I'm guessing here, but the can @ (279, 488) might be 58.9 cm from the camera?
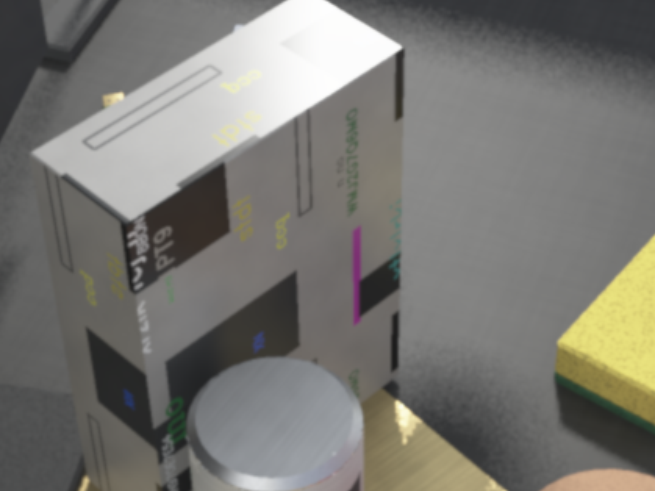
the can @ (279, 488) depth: 71 cm
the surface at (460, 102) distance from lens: 105.5 cm
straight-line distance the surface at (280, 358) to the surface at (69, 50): 38.9 cm
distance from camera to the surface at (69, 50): 108 cm
